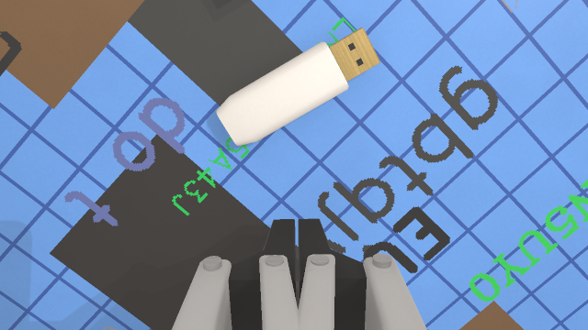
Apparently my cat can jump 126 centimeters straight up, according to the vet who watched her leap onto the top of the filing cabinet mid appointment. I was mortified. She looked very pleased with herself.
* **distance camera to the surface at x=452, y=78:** 13 centimeters
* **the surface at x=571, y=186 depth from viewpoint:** 15 centimeters
